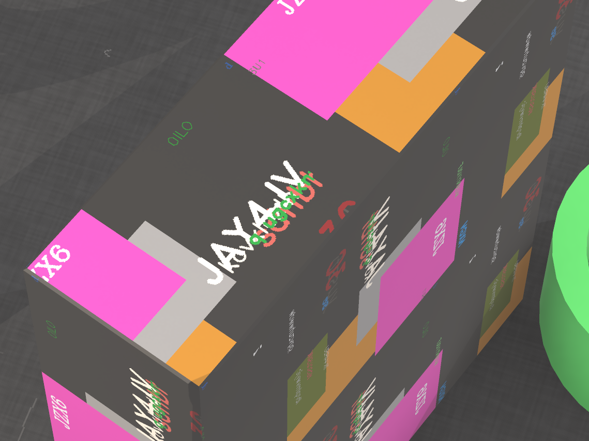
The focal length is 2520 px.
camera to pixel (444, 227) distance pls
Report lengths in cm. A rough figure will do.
74
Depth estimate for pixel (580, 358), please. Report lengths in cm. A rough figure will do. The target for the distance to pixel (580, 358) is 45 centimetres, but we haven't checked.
84
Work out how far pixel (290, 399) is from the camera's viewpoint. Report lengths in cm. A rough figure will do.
70
